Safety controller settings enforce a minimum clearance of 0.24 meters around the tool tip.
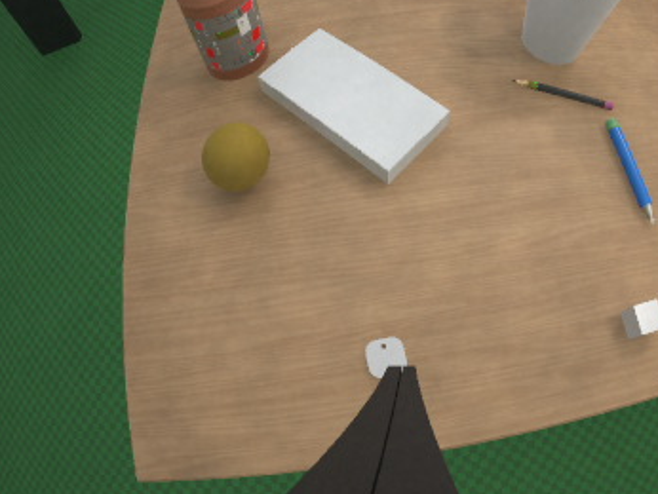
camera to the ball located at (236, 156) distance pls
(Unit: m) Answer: 0.339 meters
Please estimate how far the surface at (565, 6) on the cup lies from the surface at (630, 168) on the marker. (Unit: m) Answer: 0.154 meters
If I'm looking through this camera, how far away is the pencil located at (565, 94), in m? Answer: 0.376 meters
